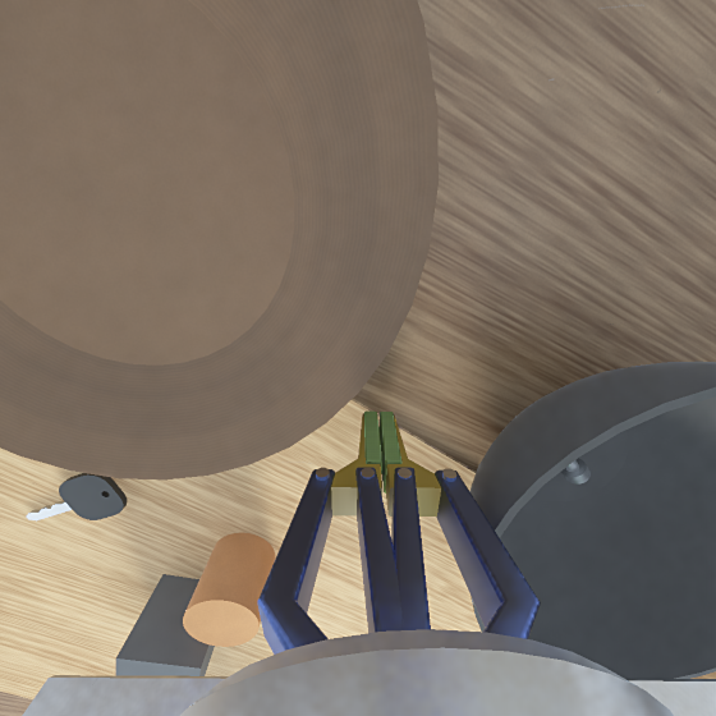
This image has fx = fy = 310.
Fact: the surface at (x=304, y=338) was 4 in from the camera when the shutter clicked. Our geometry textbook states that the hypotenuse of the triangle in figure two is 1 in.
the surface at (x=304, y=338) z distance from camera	4 in.
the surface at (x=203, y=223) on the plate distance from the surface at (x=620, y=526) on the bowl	8 in.
